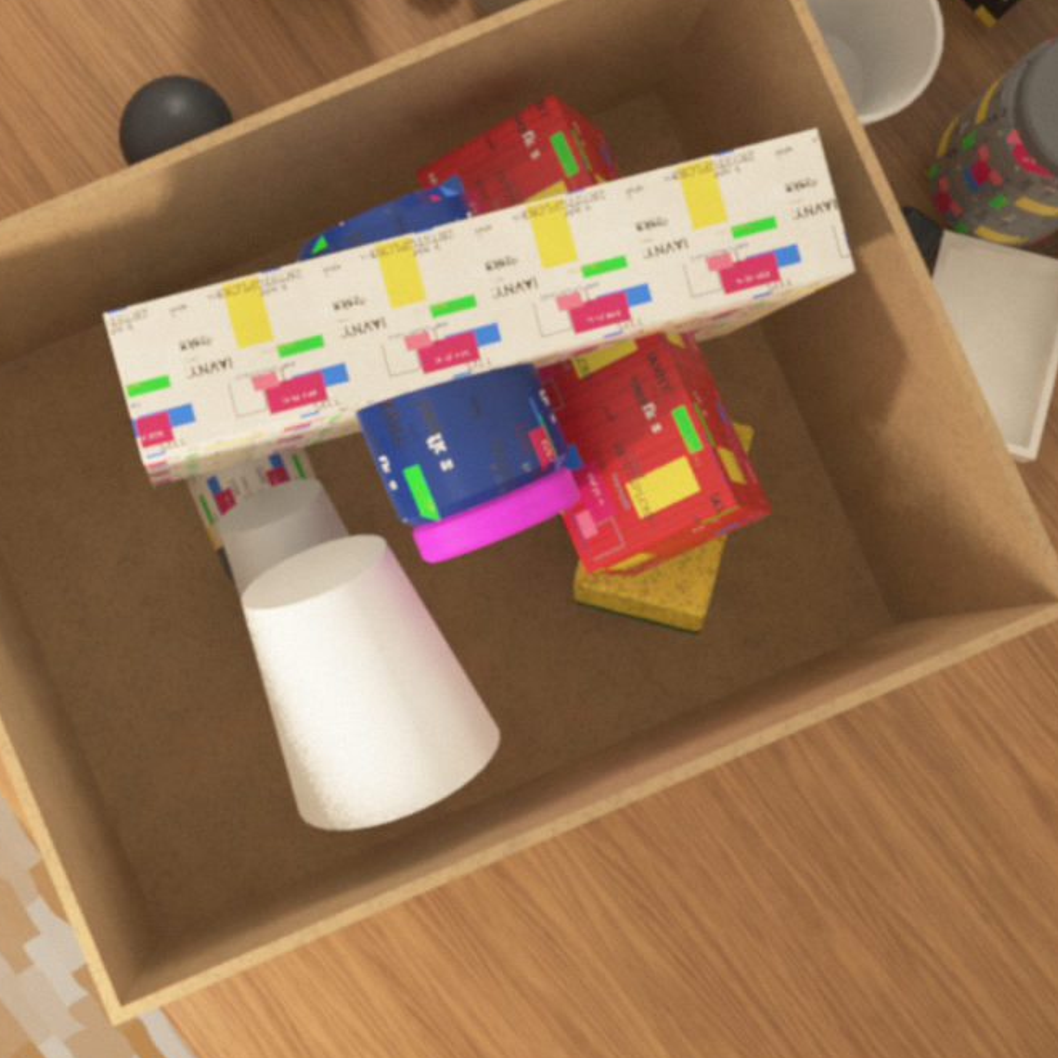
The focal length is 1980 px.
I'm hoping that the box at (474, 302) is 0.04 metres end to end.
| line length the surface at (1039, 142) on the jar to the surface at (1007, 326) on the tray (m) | 0.14 |
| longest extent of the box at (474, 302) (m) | 0.28 |
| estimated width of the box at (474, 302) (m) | 0.06 |
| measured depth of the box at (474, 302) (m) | 0.75 |
